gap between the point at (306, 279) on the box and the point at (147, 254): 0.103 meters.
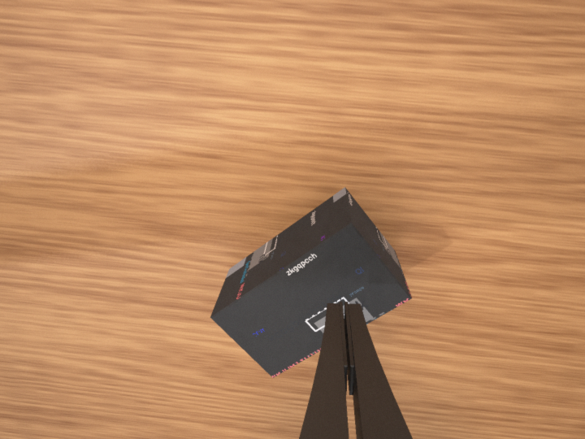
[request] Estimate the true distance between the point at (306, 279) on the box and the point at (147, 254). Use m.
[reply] 0.103 m
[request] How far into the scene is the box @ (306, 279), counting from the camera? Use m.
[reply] 0.175 m
